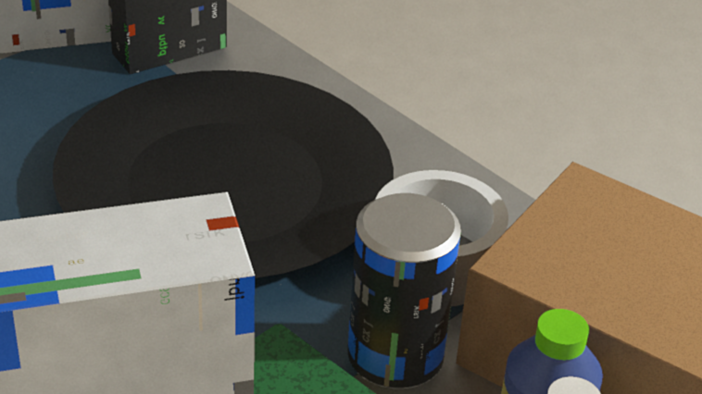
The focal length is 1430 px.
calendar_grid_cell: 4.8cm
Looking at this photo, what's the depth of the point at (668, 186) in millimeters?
Depth: 2434 mm.
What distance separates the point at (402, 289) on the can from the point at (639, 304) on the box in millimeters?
roughly 151 mm
